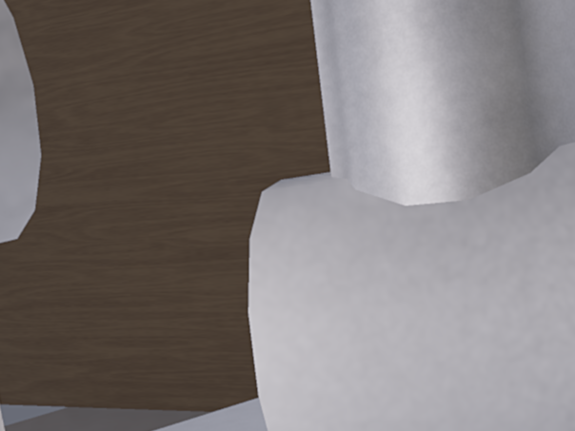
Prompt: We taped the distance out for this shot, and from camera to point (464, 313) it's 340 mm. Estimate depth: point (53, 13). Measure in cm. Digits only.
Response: 388

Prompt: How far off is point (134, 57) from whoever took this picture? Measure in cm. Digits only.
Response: 373.9

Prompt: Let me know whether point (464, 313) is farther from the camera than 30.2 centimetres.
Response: yes

